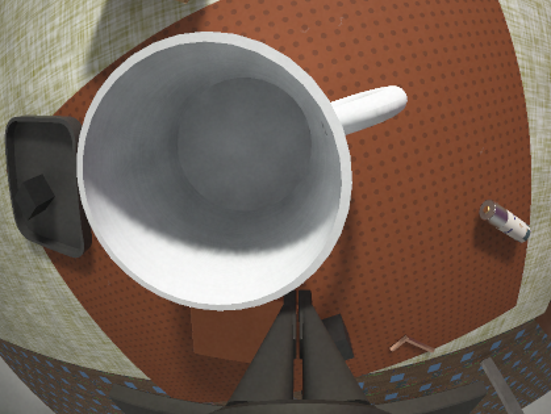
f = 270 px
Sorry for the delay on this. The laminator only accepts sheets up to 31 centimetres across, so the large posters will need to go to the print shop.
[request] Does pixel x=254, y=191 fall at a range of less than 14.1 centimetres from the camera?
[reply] No.
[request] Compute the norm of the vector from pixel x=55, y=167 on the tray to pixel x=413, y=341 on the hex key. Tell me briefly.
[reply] Roughly 36.9 centimetres.
